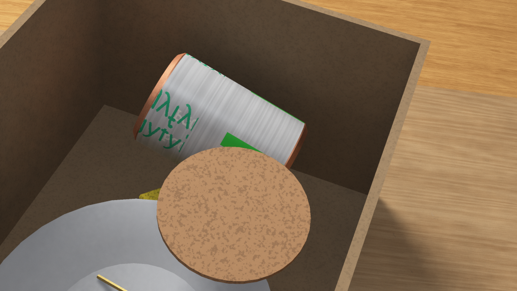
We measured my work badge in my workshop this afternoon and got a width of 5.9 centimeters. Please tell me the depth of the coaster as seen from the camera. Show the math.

Actual size ~ 10.1 cm
Opposite edges: (156, 215), (310, 215)
Apparent size = 310 - 156 = 154 px
Focal length ~ 820 px
Distance from the camera = focal length * actual size / apparent size = 820 * 10.1 / 154 = 53.8 cm
